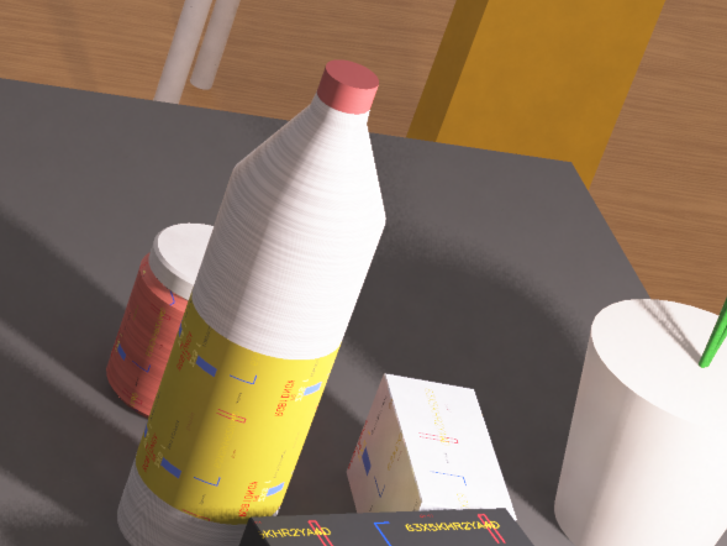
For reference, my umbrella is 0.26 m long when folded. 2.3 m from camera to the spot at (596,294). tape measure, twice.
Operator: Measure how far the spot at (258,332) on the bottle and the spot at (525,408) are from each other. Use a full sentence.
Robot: The Euclidean distance from the spot at (258,332) on the bottle to the spot at (525,408) measures 0.4 m.
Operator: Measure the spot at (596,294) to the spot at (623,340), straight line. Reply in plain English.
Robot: Straight-line distance, the spot at (596,294) to the spot at (623,340): 0.32 m.
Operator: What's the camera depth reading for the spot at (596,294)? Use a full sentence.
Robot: The spot at (596,294) is at a depth of 2.3 m.
